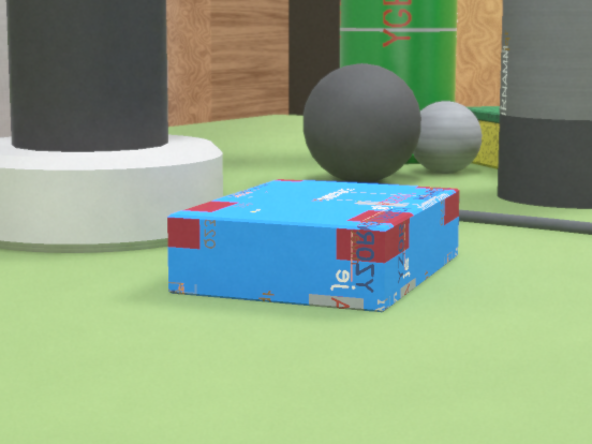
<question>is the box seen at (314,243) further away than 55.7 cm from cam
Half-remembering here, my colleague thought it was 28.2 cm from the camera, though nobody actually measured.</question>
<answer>nope</answer>
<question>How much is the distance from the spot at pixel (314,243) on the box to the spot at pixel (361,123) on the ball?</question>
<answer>about 25.1 cm</answer>
